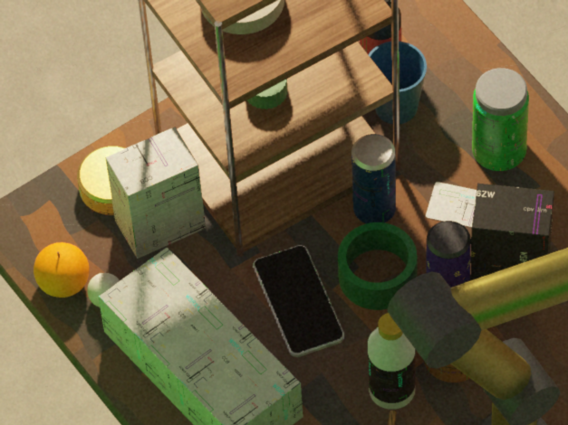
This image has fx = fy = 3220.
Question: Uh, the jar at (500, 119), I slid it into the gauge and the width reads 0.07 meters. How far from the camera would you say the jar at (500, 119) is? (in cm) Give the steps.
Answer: Real size = 7.0 cm (given)
Endpoints: (473, 118), (527, 120)
Size in pixels = √((527 - 473)² + (120 - 118)²) = 54 px
Distance from the camera = focal length · real size / size in pixels = 3220 · 7.0 / 54 = 417.4 cm
